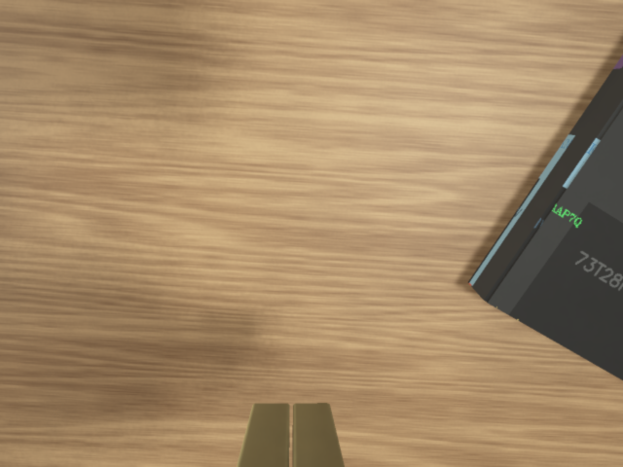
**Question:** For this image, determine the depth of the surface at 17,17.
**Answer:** 0.155 m

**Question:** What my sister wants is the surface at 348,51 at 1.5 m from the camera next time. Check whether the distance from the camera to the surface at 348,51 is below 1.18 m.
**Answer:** Yes

